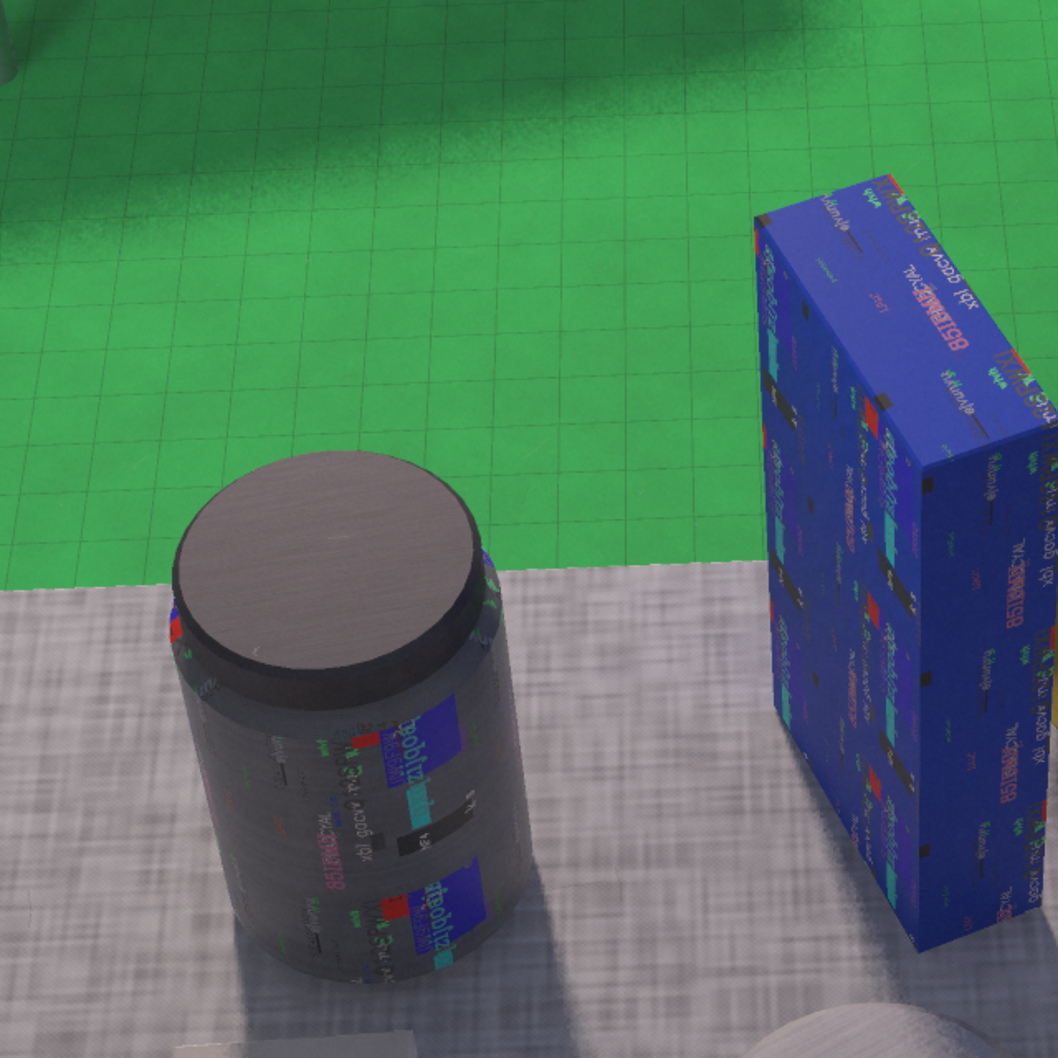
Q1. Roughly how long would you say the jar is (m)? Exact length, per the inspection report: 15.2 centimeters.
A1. 0.152 meters

